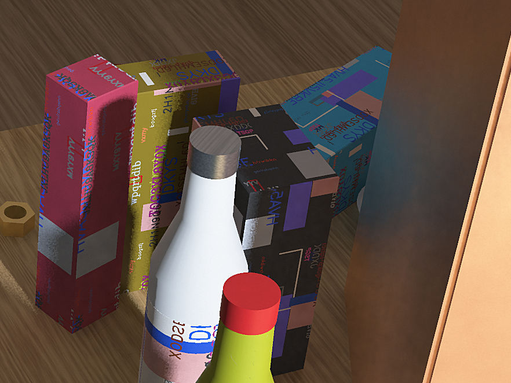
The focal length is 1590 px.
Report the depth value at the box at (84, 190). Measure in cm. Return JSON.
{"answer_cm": 103.6}

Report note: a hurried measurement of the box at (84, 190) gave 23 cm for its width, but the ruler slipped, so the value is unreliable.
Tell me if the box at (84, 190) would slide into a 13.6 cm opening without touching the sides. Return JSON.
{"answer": true}

